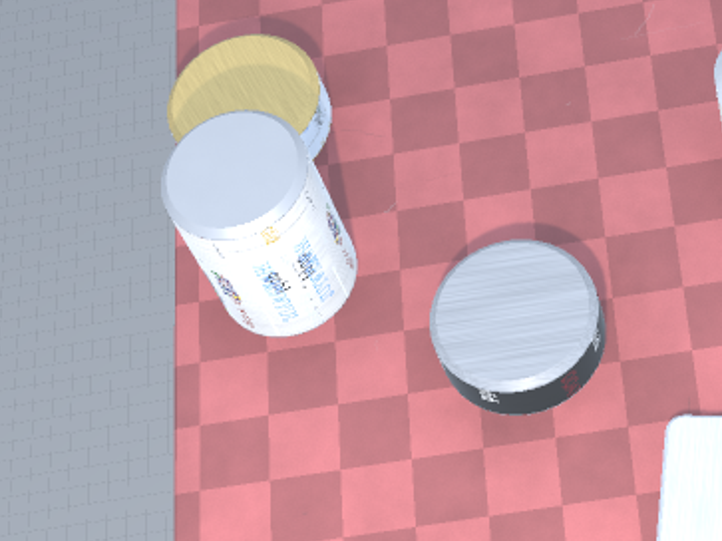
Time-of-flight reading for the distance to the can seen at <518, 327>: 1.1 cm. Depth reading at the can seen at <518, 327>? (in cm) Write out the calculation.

1.1 cm can't be right, so I'll go by the picture.
Actual span ≈ 8.2 cm
Edges: (438, 353), (597, 301)
Span in the image = √((597 − 438)² + (353 − 301)²) = 167 px
Focal length ≈ 2170 px
Depth = focal length × actual span ÷ span in the image = 2170 × 8.2 ÷ 167 = 106.6 cm
